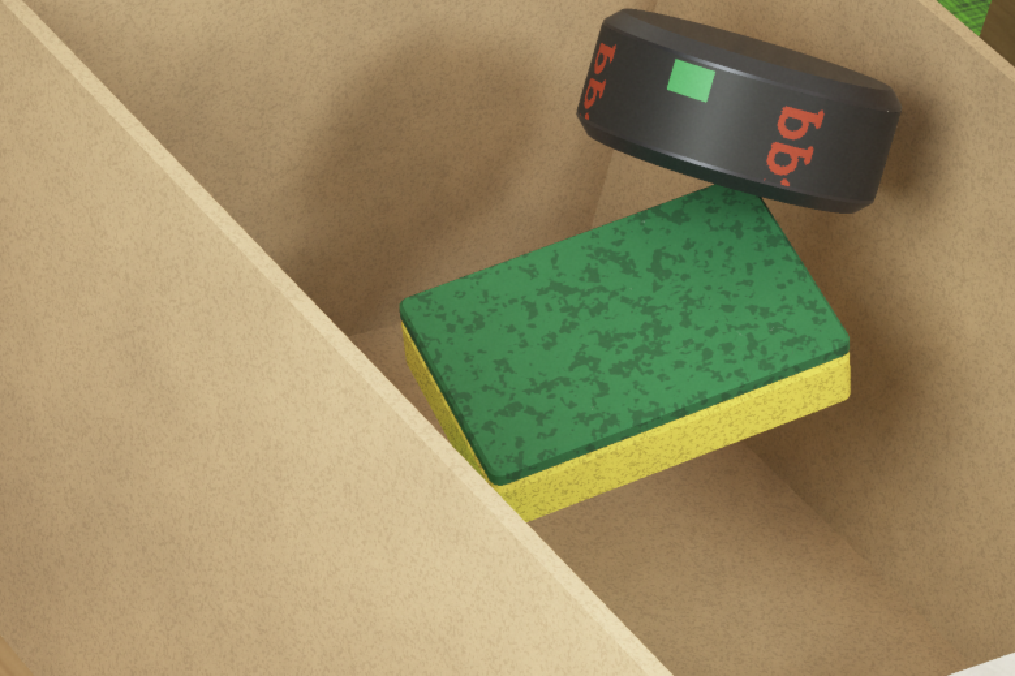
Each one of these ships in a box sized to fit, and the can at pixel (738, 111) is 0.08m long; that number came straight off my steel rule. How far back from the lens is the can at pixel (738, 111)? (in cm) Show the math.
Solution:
True span = 8.0 cm (given)
Opposite edges: (590, 67), (887, 156)
Apparent span = √((887 - 590)² + (156 - 67)²) = 310 px
Focal length ≈ 4630 px
Depth = focal length · true span / apparent span = 4630 · 8.0 / 310 = 119.5 cm
